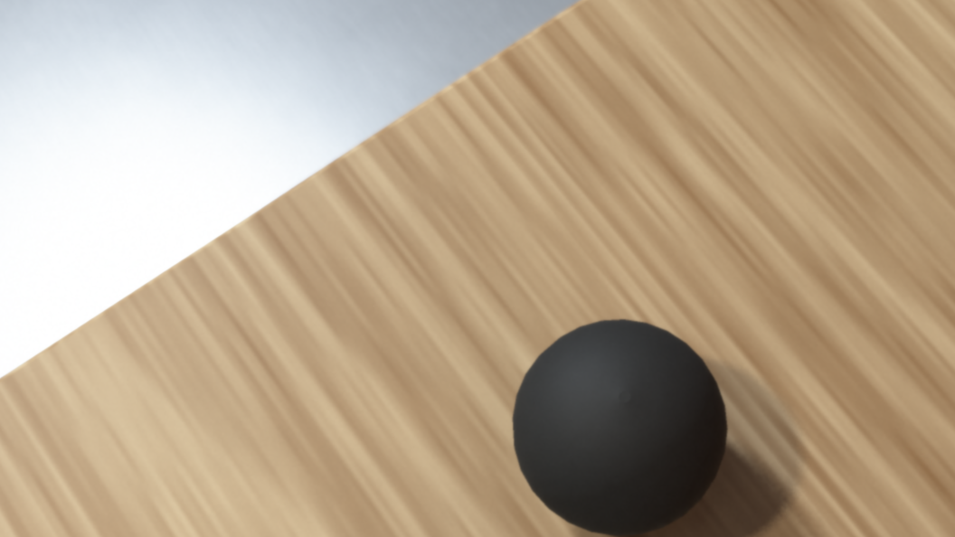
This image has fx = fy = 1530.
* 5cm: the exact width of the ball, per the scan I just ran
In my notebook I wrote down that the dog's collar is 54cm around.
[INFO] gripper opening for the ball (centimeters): 5
